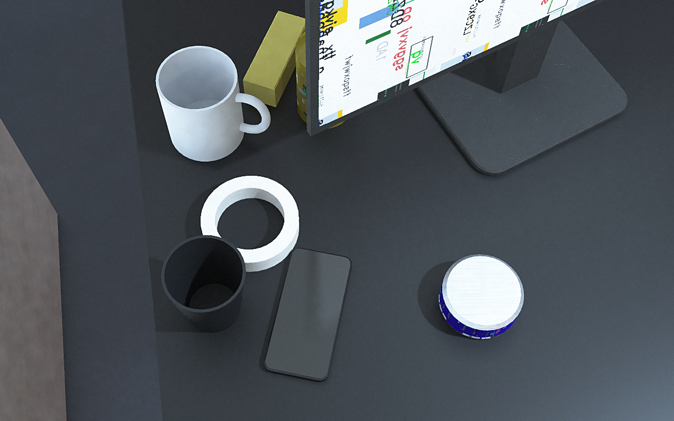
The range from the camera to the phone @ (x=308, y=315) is 0.87 m.
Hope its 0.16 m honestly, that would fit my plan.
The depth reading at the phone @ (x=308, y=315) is 0.87 m.
